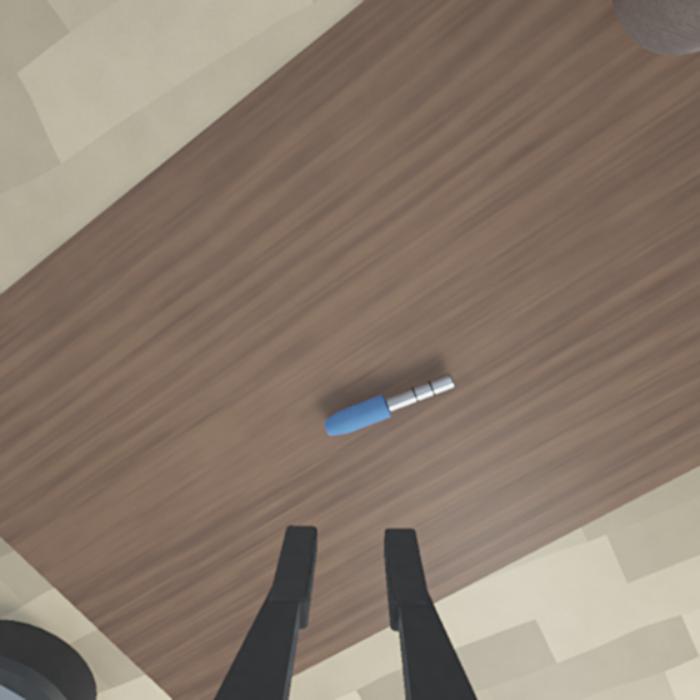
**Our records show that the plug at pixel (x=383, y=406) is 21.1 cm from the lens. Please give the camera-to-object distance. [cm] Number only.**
21.1

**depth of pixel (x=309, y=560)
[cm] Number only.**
9.9

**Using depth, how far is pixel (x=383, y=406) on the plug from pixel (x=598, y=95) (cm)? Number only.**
17.1

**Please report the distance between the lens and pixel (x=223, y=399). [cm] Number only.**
22.3

